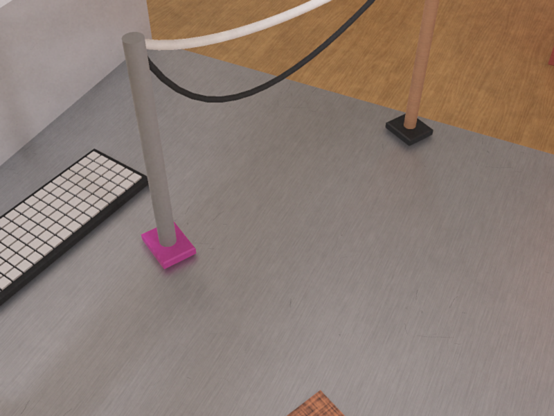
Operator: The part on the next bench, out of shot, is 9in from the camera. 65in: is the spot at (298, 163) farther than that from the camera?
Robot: no
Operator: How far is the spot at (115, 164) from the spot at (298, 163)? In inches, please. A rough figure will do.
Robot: They're about 12in apart.
